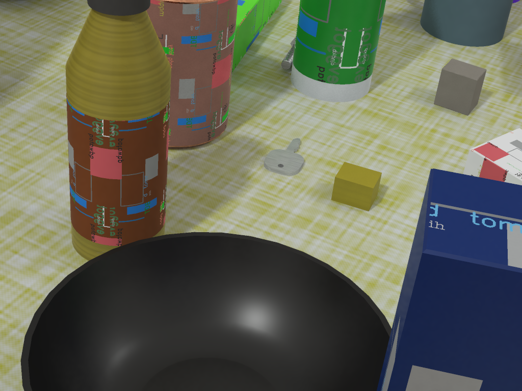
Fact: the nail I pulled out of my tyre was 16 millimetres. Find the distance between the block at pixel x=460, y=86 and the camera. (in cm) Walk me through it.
Real size ≈ 3.2 cm
Edges: (439, 80), (479, 93)
Apparent size = √((479 − 439)² + (93 − 80)²) = 42 px
Focal length ≈ 900 px
Distance from the camera = focal length × real size ÷ apparent size = 900 × 3.2 ÷ 42 = 68.6 cm
